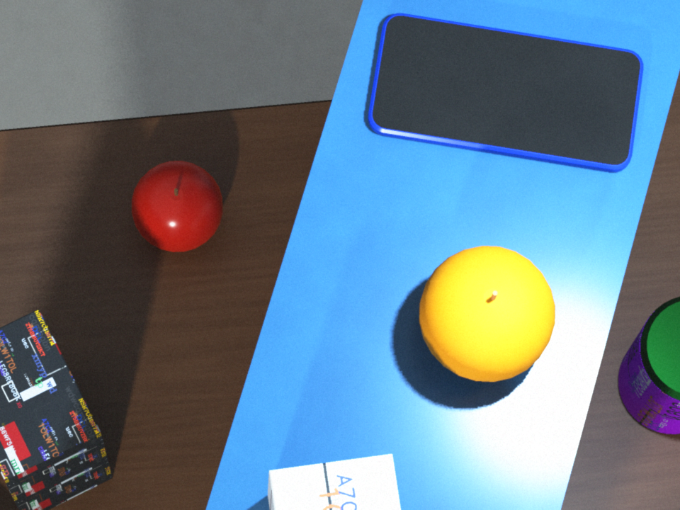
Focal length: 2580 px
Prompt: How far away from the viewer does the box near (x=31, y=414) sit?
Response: 1.62 metres

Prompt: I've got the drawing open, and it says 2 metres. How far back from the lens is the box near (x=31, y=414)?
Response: 2 metres

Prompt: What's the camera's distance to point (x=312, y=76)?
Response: 3.45 metres

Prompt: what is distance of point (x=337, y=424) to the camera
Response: 1.69 metres

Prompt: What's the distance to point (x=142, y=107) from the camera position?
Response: 3.43 metres

